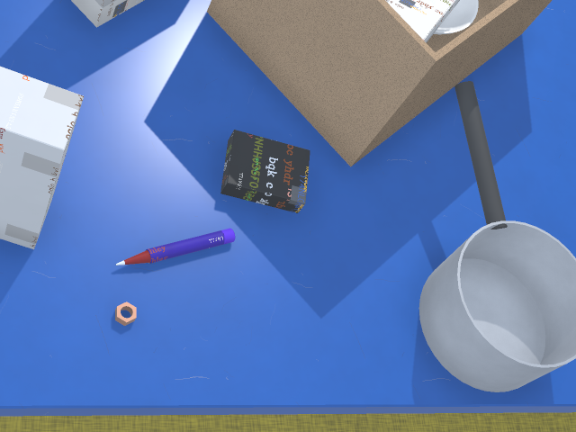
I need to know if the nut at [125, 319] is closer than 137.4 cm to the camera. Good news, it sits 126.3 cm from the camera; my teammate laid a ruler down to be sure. yes
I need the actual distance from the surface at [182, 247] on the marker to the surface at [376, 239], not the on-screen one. 30.4 cm
